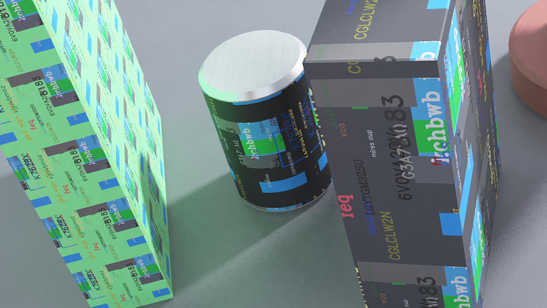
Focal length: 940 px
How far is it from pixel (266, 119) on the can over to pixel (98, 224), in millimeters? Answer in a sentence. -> The 3D distance between pixel (266, 119) on the can and pixel (98, 224) comes to 125 mm.
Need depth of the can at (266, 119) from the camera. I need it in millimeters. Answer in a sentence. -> Measured from the camera, the can at (266, 119) is 606 mm away.
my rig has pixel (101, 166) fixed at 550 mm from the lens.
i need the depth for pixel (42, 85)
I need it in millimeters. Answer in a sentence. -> The distance between the lens and pixel (42, 85) is 509 mm.
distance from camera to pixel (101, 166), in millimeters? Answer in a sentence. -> Relative to the camera, pixel (101, 166) sits at a depth of 550 mm.
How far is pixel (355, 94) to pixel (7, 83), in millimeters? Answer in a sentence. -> The vector from pixel (355, 94) to pixel (7, 83) has a length of 192 mm.
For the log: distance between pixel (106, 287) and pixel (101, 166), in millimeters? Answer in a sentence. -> Taking depth into account, pixel (106, 287) and pixel (101, 166) are 104 mm apart.
